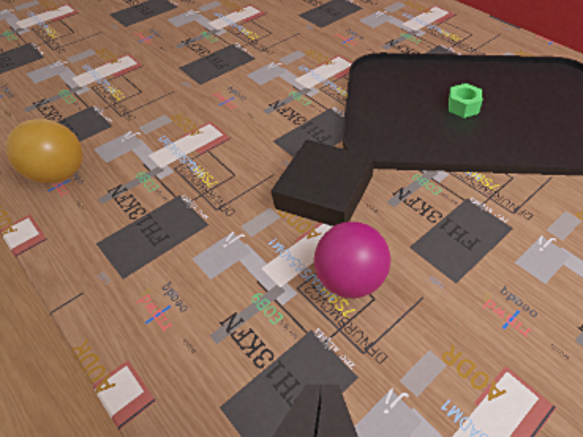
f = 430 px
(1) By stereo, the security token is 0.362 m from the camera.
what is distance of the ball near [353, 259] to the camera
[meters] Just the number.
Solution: 0.287
